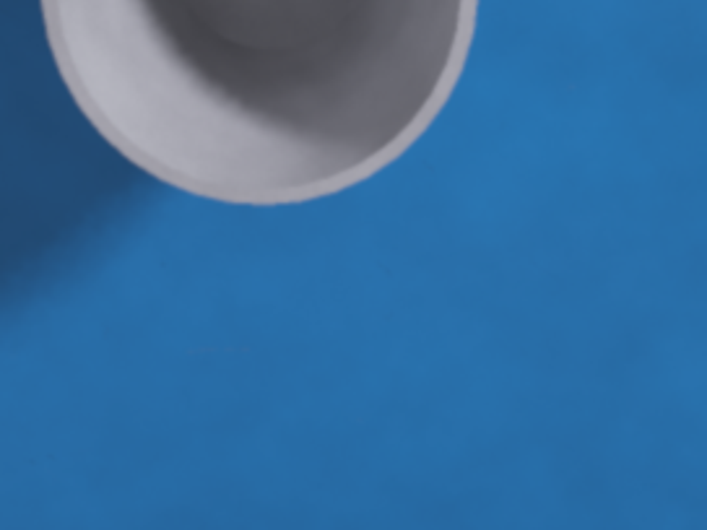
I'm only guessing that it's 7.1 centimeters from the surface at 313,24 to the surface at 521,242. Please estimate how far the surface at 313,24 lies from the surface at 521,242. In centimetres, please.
8.4
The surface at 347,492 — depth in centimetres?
34.7
